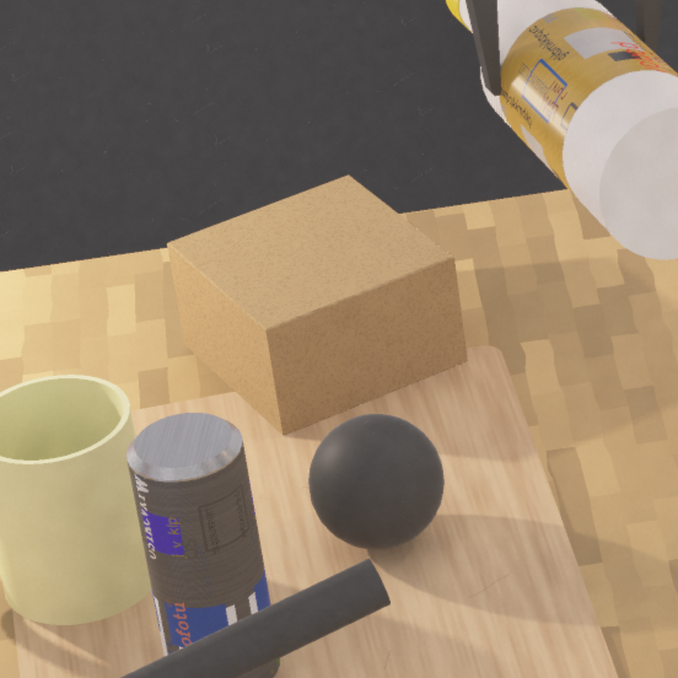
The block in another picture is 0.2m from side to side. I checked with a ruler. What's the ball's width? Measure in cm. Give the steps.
Depth ~ 171.9 cm
Endpoints: (328, 434), (423, 528)
Size in the image = sqrt((423 - 328)**2 + (528 - 434)**2) = 134 px
Focal length ~ 3540 px
Real size = depth * size in the image / focal length = 171.9 * 134 / 3540 = 6.5 cm
